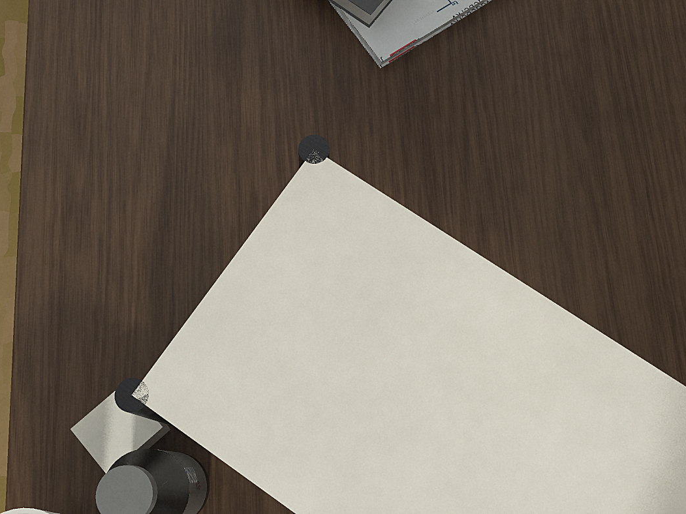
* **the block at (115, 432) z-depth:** 53.4 cm.
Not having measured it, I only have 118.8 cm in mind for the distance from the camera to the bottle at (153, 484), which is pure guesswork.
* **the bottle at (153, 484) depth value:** 41.3 cm.
